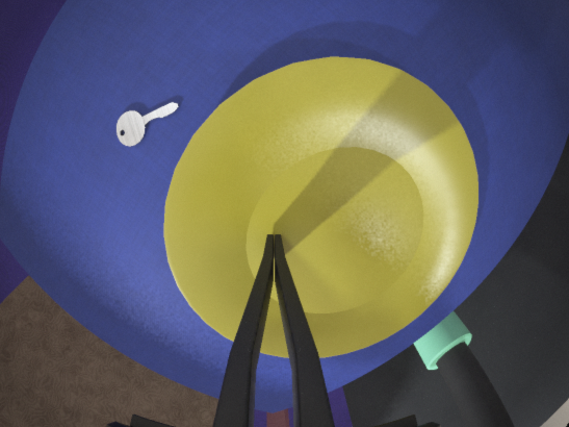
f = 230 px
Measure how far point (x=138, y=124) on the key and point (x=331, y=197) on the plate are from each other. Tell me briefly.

roughly 13 cm

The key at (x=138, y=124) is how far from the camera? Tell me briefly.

Roughly 11.1 cm from the viewpoint.

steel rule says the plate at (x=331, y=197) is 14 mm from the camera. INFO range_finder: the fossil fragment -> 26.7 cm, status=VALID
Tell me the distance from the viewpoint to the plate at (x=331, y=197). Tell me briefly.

It looks closer to 14 cm, so I'd double-check that 14 mm.

